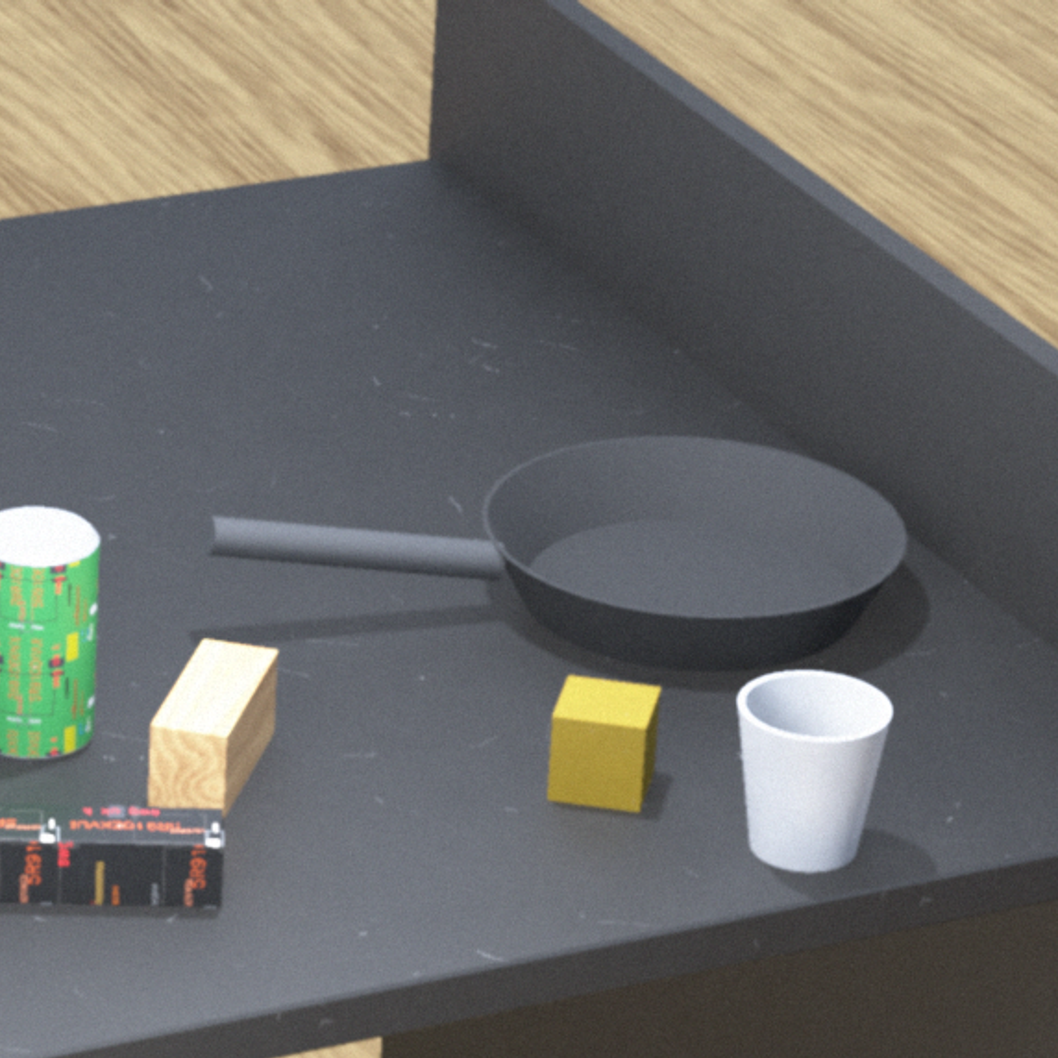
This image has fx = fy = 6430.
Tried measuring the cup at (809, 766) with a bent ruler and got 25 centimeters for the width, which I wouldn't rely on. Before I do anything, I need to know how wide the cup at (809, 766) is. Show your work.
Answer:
Depth ≈ 333.2 cm
Edge pixels: (744, 771), (875, 771)
Size in pixels = 875 - 744 = 131 px
Real size = depth × size in pixels / focal length = 333.2 × 131 / 6430 = 6.8 cm
